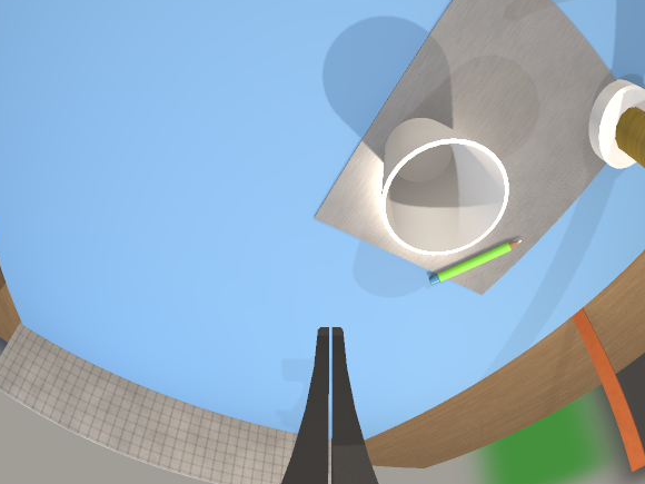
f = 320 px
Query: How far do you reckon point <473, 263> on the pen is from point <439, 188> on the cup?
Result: 4.5 inches
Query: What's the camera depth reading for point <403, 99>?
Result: 9.1 inches
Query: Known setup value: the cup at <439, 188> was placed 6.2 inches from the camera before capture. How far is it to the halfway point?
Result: 3.1 inches
